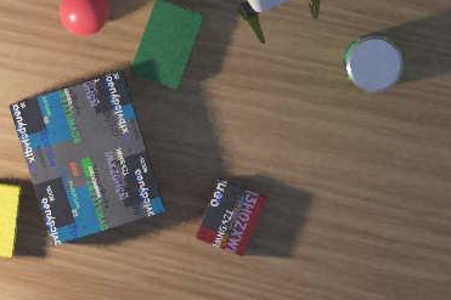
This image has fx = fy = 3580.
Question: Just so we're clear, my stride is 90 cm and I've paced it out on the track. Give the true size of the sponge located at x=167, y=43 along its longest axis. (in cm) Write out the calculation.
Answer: Distance from the camera ~ 477.9 cm
Endpoints: (153, 80), (180, 6)
Size in pixels = sqrt((180 - 153)**2 + (80 - 6)**2) = 79 px
Real size = distance from the camera * size in pixels / focal length = 477.9 * 79 / 3580 = 10.5 cm
